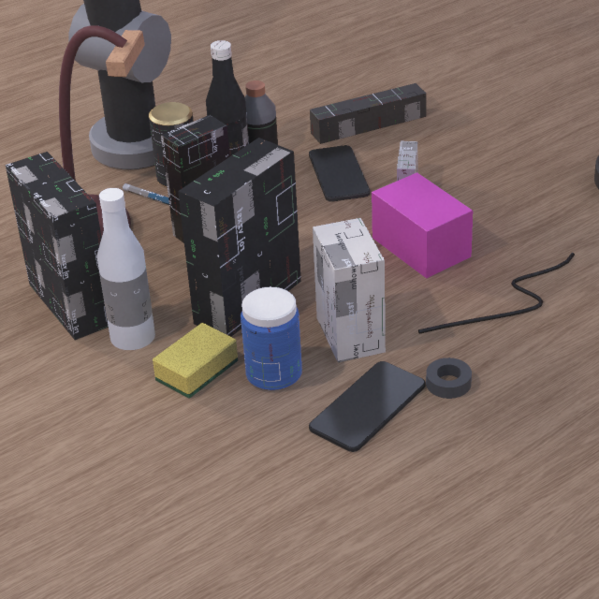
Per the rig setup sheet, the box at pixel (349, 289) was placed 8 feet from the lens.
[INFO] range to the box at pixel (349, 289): 8 feet
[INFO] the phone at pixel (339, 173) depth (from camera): 10 feet
